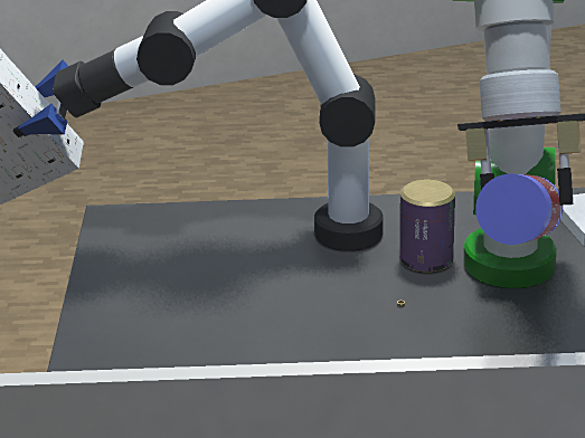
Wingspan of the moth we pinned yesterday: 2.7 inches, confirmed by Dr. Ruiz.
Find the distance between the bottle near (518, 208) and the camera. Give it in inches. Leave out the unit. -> 44.1
